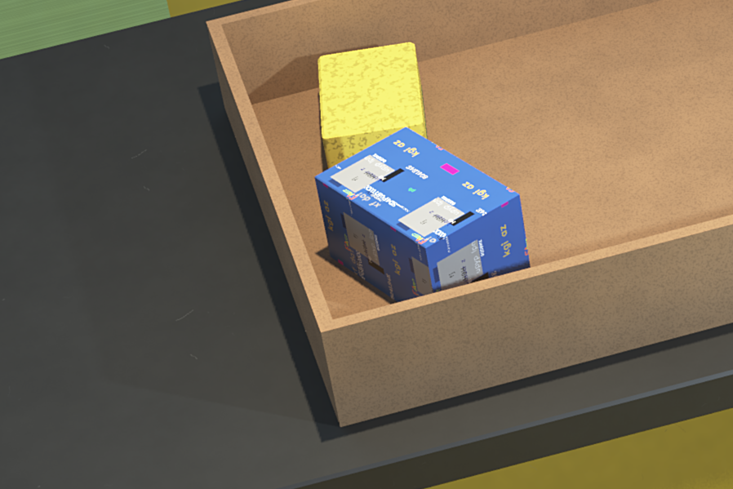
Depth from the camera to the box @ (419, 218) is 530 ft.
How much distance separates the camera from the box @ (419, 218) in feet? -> 530 ft can't be right. It looks like about 6 ft.
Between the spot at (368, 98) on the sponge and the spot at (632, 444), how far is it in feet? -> 3 ft
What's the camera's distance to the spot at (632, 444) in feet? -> 9 ft
